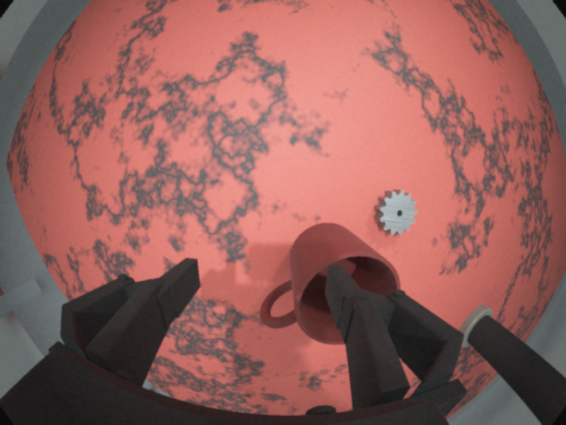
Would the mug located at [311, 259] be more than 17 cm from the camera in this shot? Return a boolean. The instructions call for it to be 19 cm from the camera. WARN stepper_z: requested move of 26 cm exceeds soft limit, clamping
false
